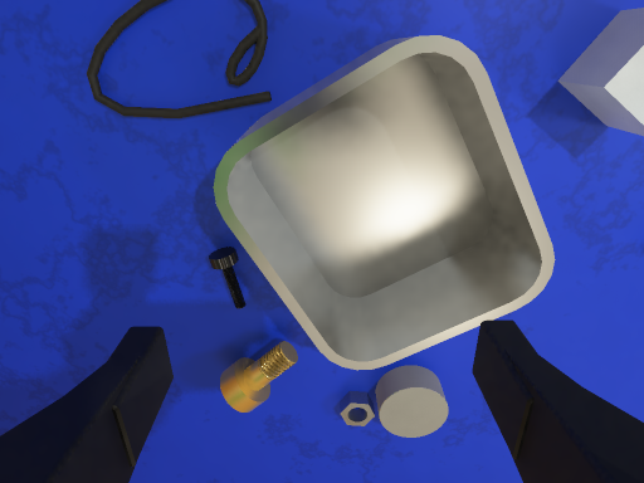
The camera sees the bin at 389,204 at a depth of 0.277 meters.
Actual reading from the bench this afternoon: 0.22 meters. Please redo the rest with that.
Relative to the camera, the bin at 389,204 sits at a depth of 0.22 meters.
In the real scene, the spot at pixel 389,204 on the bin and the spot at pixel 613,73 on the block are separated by 0.108 meters, point to point.
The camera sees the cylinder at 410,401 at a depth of 0.257 meters.
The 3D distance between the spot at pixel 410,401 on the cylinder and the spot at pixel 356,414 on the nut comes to 0.045 meters.
